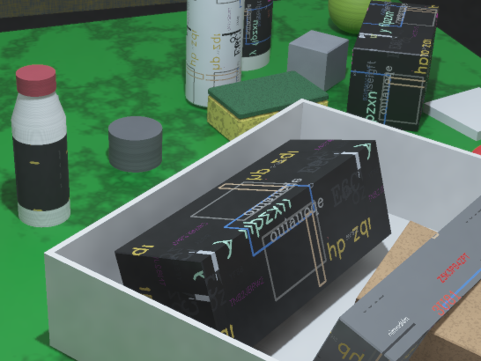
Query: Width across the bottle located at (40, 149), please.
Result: 4 cm
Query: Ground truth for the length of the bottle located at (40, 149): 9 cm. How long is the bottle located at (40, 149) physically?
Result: 9 cm
